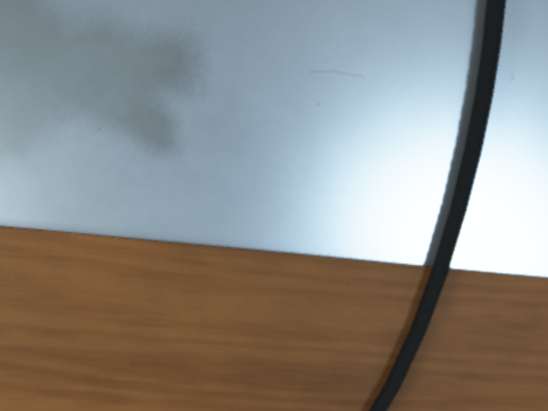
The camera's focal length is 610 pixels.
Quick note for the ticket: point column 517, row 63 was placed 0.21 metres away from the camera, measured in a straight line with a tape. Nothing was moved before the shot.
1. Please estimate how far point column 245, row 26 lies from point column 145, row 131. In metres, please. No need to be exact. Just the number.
0.05
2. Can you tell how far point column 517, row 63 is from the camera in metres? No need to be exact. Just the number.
0.21
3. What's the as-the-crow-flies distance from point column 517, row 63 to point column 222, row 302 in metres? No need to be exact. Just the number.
0.13
